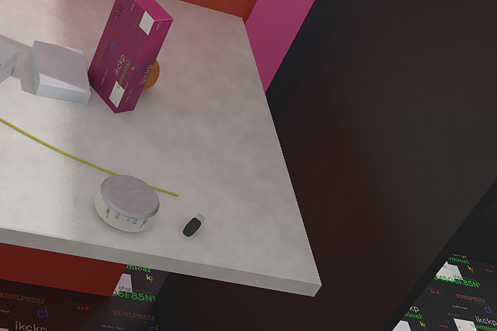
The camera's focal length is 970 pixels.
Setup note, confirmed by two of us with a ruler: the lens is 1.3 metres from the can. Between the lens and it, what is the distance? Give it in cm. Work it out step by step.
Depth = 130.0 cm (from the question)
Answer: 130.0 cm
